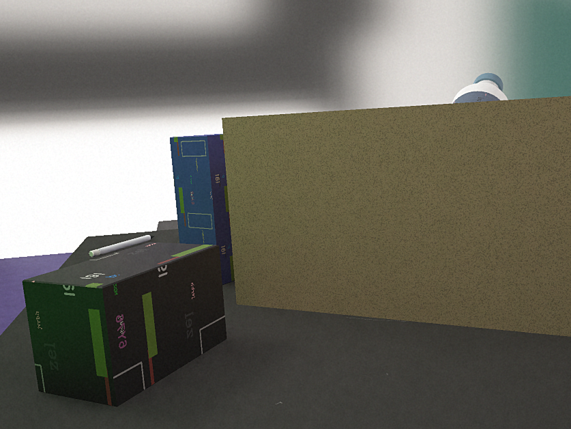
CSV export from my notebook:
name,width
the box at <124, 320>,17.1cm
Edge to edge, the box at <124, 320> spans 17.1cm.
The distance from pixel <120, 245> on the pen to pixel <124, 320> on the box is 65.2cm.
